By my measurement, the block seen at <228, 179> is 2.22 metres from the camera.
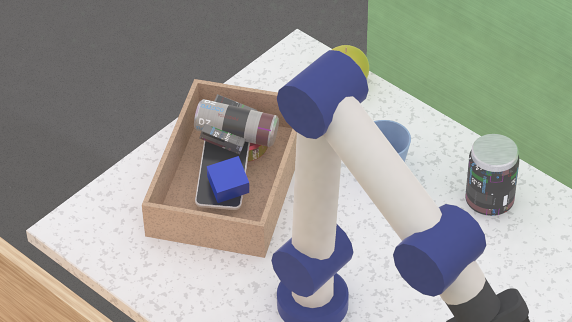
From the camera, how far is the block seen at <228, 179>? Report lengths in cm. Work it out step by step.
Distance = 222.0 cm (as stated)
No estimate is needed, so the answer is 222.0 cm.
